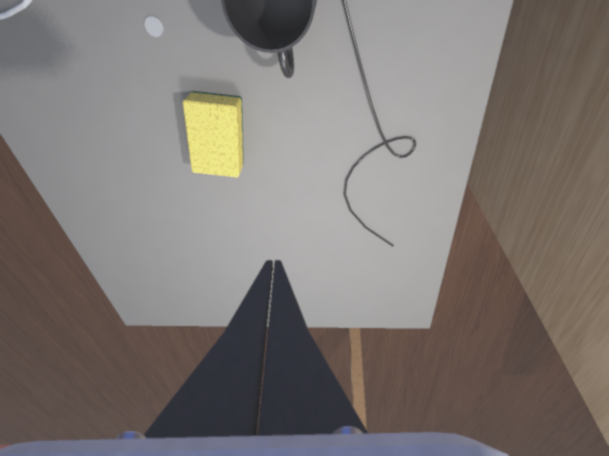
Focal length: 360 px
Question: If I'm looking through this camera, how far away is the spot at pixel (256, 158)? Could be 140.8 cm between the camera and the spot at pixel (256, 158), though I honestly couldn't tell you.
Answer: 54.3 cm

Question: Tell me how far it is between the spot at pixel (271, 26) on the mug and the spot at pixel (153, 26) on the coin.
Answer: 14.5 cm

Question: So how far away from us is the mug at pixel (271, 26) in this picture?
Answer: 42.4 cm

